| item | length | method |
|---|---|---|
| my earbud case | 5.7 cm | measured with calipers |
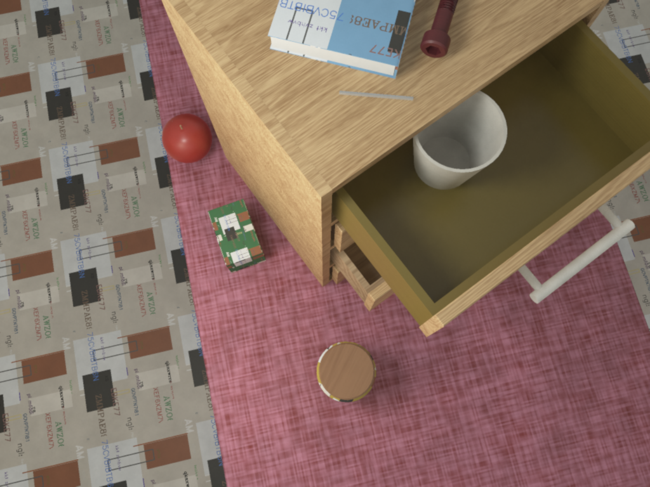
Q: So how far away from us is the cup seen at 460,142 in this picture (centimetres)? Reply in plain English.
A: Roughly 62.9 cm from the viewpoint.
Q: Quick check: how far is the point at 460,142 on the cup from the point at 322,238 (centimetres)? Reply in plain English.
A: They're about 17.5 cm apart.
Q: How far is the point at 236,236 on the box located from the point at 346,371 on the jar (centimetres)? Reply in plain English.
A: About 26 cm.
